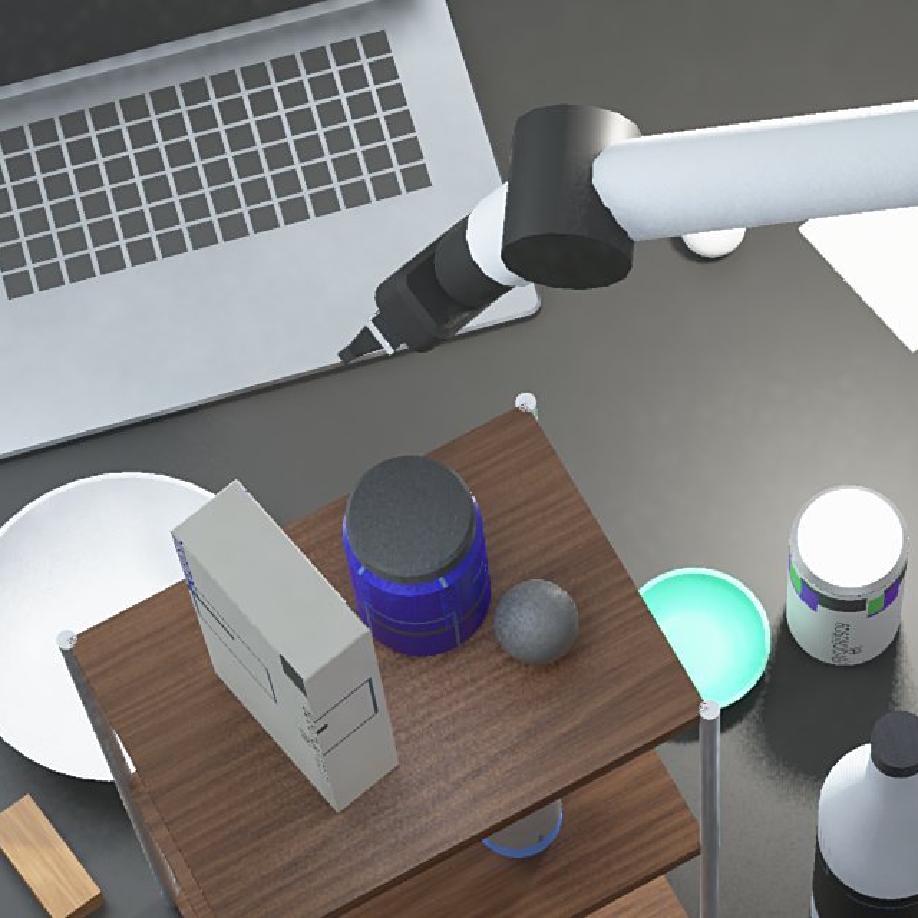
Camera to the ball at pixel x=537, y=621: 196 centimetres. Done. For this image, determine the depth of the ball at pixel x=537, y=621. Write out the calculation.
Distance from the camera = 196.0 cm, as given
No estimate is needed, so the answer is 196.0 cm.
